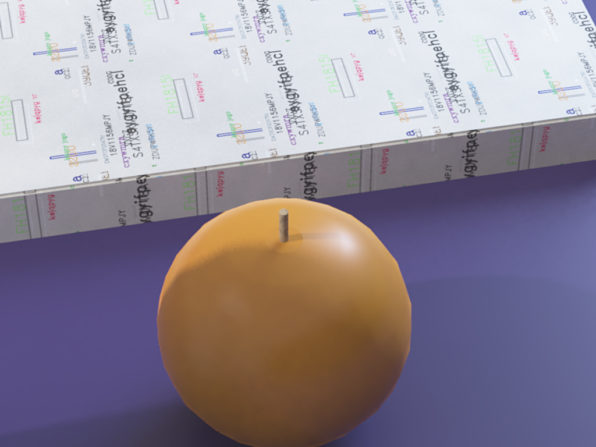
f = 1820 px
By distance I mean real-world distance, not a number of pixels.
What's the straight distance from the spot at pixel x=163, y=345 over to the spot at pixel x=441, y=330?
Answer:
About 3.8 inches
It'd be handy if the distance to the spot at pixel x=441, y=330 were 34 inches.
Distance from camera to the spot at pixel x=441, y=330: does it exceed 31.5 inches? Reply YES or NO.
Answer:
NO
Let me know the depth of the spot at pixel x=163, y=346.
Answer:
About 19.6 inches
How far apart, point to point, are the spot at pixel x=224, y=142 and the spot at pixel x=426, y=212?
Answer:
About 2.7 inches
